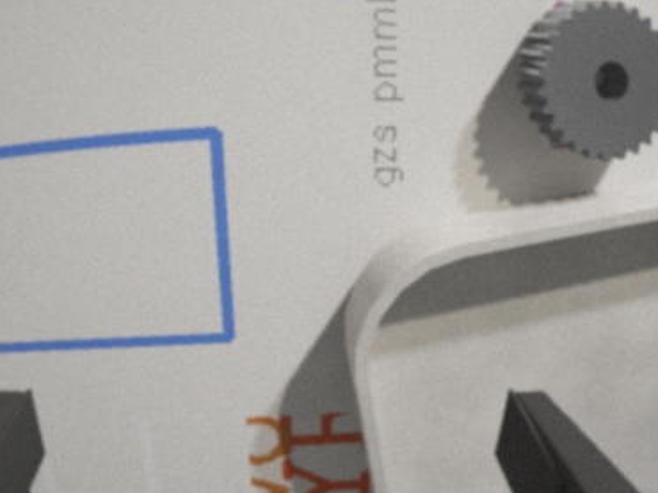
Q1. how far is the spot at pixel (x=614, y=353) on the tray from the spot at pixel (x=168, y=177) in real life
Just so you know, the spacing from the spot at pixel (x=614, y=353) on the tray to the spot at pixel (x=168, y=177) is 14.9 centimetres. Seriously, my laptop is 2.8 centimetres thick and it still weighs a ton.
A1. 14.9 centimetres

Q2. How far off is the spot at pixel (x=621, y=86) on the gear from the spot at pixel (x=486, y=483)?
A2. approximately 13.6 centimetres

